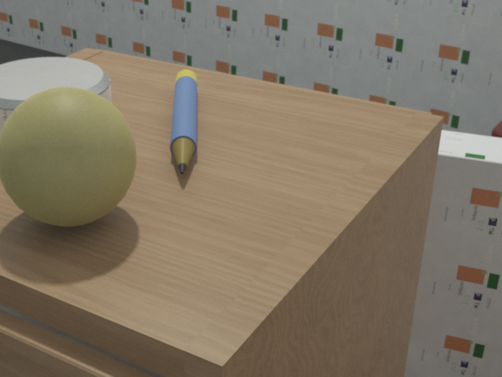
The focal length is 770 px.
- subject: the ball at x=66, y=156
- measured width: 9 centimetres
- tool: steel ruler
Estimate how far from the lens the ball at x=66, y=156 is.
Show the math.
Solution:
True size = 9.0 cm, as given
Edge pixels: (16, 107), (115, 205)
Size in pixels = √((115 − 16)² + (205 − 107)²) = 139 px
Depth = focal length × true size / size in pixels = 770 × 9.0 / 139 = 49.9 cm
